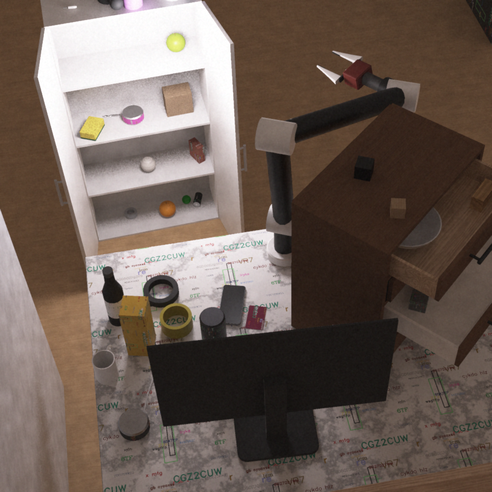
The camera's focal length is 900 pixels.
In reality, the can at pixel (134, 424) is 8 centimeters wide.
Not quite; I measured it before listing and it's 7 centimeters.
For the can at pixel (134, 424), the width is 7 centimeters.
